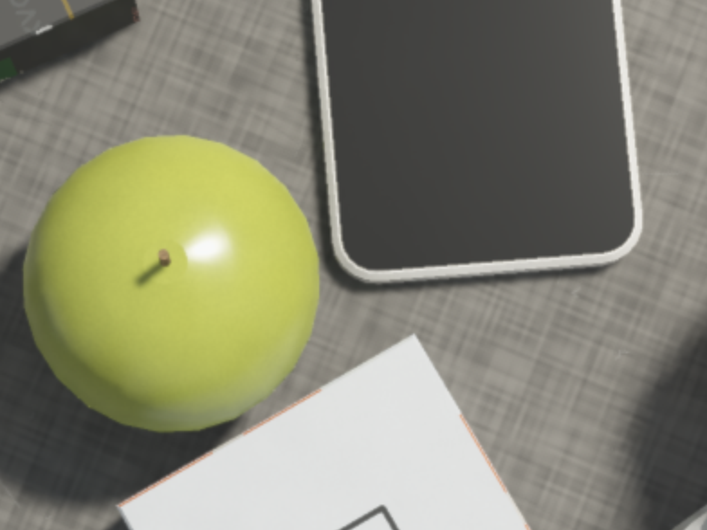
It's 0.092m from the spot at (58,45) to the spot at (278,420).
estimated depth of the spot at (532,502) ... 0.489m
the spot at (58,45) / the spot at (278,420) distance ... 0.092m
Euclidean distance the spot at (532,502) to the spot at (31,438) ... 0.103m
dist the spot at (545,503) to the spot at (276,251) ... 0.084m
